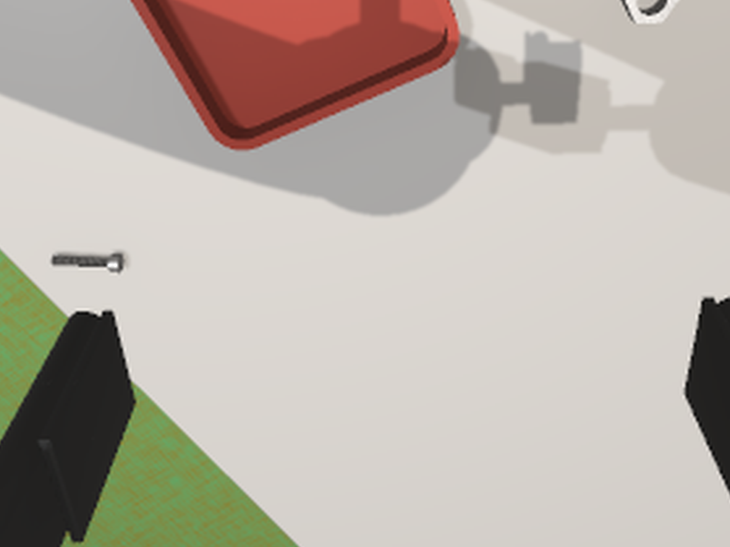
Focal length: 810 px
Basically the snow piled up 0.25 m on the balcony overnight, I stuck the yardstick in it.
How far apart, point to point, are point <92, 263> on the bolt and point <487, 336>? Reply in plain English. Straight line: 0.21 m.
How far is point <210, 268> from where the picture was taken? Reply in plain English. Roughly 0.41 m from the viewpoint.
